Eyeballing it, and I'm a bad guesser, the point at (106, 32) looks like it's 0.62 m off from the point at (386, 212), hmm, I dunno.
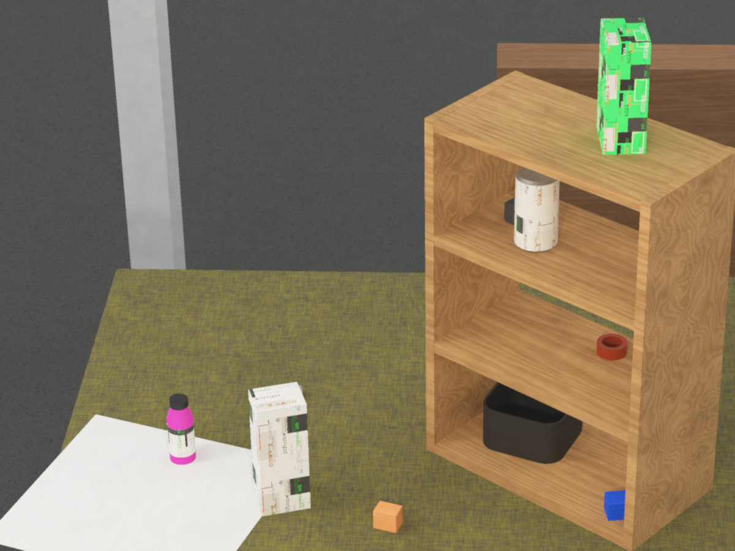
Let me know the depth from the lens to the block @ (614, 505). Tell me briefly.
The block @ (614, 505) sits 3.35 m from the camera.
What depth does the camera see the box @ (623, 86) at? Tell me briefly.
The box @ (623, 86) sits 3.09 m from the camera.
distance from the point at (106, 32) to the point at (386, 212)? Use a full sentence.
The straight-line distance between the point at (106, 32) and the point at (386, 212) is 1.46 m.
